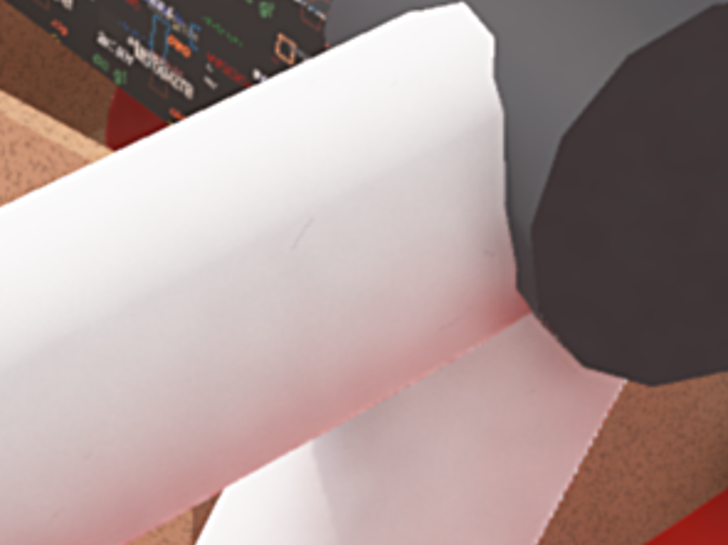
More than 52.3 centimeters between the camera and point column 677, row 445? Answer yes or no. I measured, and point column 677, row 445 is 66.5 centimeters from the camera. yes
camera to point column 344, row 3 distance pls 39.1 centimeters
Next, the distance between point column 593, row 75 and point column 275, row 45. 29.8 centimeters
